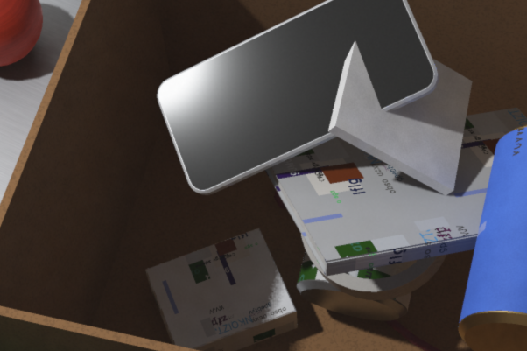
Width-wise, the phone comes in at 3.1 in.
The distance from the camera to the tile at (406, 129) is 29.6 in.
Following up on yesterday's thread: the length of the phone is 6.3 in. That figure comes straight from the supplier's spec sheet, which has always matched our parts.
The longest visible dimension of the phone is 6.3 in.
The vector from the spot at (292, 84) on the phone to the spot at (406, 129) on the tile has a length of 2.8 in.
